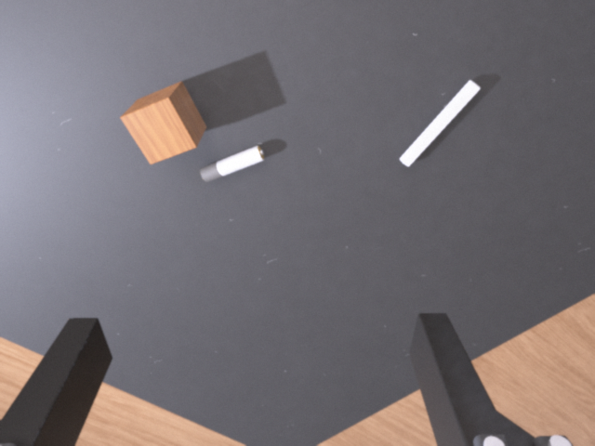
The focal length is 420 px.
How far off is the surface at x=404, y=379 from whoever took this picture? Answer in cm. About 43 cm
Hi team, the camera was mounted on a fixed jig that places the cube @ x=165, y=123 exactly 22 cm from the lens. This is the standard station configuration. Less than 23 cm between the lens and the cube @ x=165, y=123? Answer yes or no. Yes
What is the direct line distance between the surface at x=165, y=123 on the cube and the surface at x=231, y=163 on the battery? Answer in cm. About 5 cm
